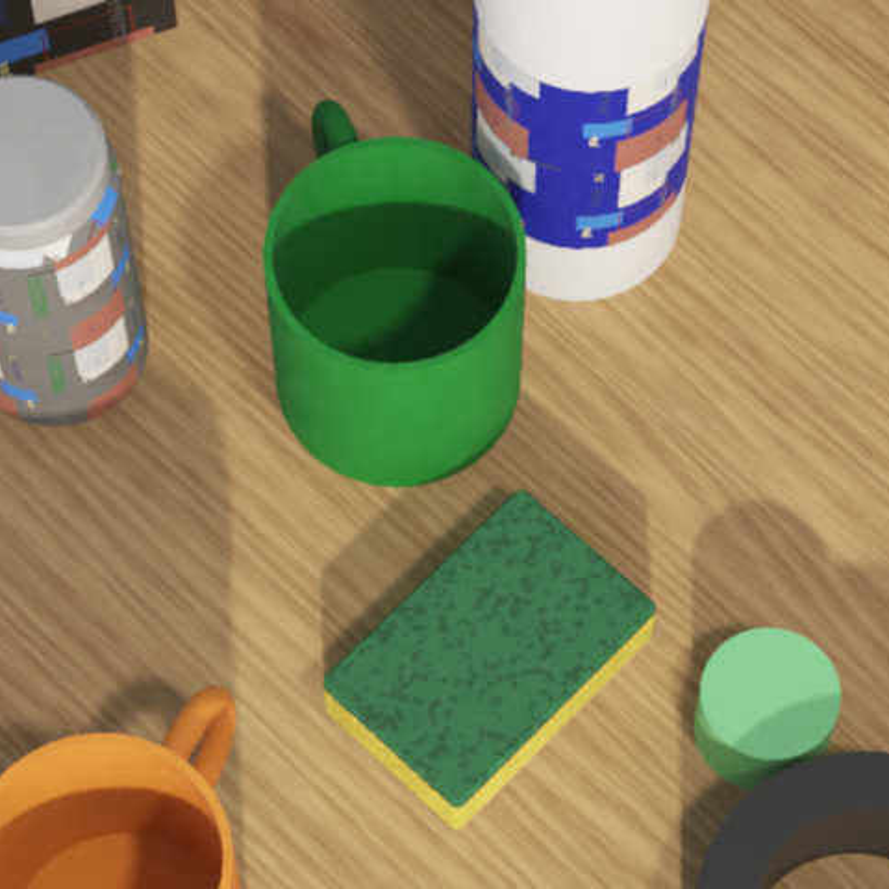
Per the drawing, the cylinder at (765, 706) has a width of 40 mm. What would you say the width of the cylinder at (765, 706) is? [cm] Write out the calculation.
Actual span = 4.0 cm (as stated)
So the width is 4.0 cm.
